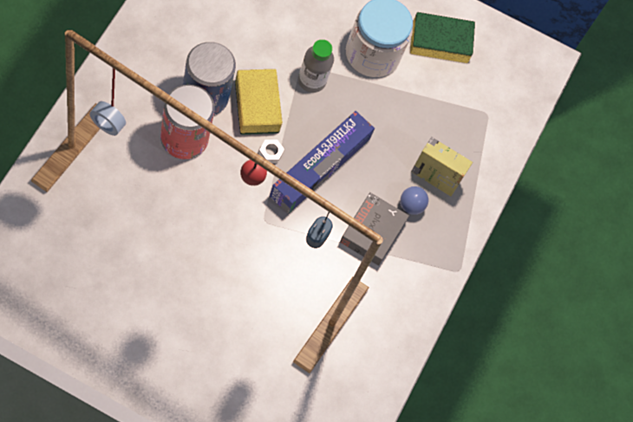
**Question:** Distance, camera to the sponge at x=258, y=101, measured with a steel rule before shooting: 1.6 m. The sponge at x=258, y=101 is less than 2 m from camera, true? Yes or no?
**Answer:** yes

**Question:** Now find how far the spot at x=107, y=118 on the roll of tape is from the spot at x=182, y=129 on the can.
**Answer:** 0.13 m

